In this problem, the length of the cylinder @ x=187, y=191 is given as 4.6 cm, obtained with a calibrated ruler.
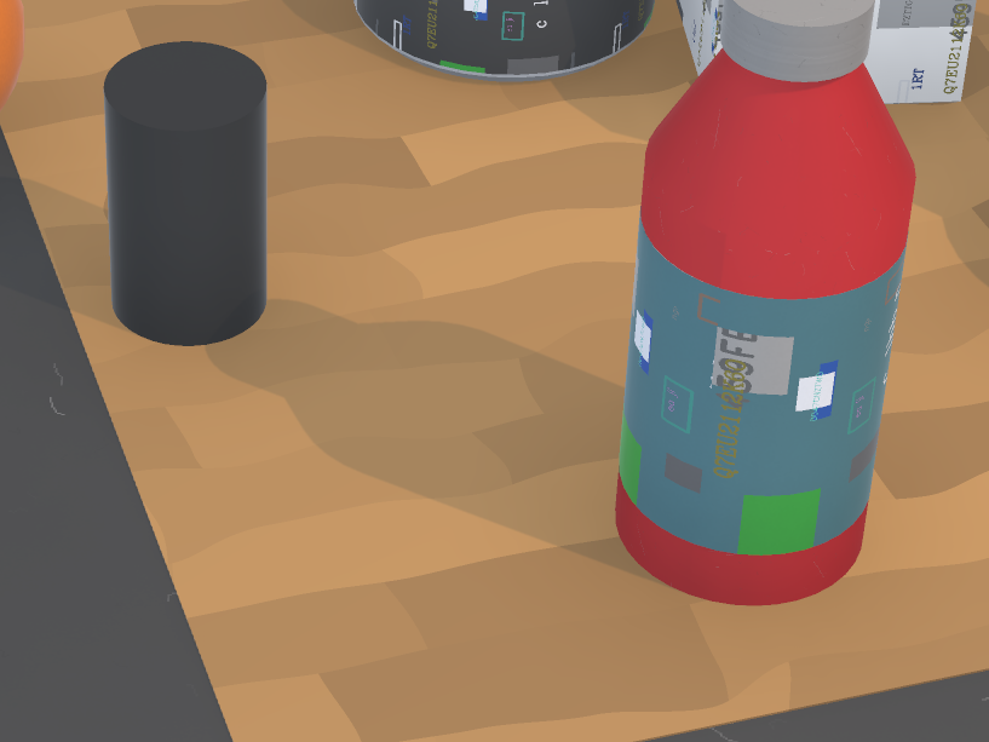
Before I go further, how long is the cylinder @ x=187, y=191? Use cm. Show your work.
True size = 4.6 cm, as given
So the length is 4.6 cm.
